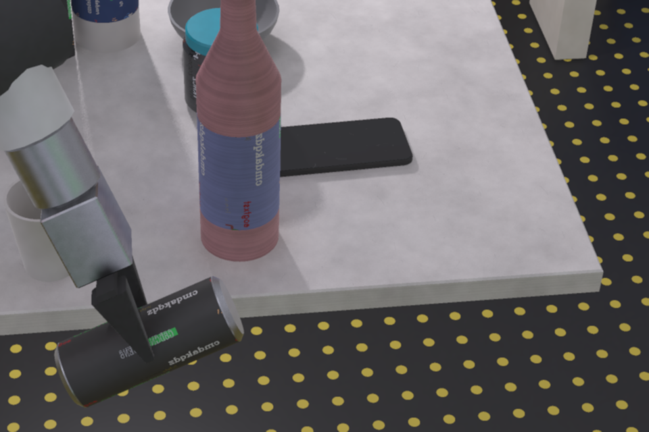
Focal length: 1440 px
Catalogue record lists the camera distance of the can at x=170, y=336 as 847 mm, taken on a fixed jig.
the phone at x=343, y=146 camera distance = 1210 mm
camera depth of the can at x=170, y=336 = 847 mm
